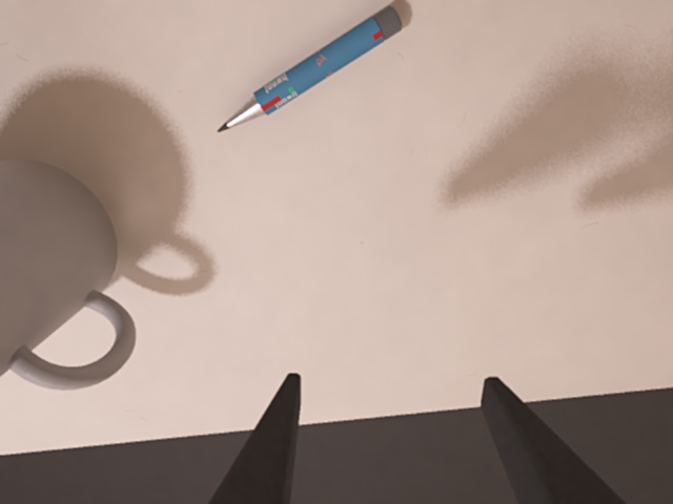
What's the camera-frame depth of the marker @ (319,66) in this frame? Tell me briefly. That's 213 mm.
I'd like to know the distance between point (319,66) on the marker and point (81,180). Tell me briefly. Roughly 142 mm.
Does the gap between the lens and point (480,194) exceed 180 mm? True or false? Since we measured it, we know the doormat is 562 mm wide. True
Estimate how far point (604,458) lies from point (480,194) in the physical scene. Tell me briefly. I get 1439 mm.
